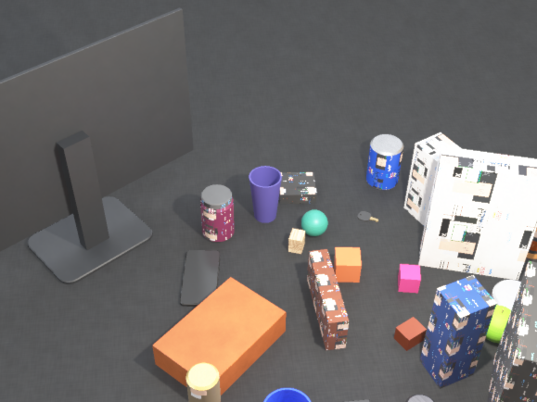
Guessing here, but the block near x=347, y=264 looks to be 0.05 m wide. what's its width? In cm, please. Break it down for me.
Depth ≈ 154.5 cm
Opposite edges: (334, 264), (361, 264)
Apparent size = 361 − 334 = 27 px
Focal length ≈ 780 px
True size = depth × apparent size / focal length = 154.5 × 27 / 780 = 5.3 cm
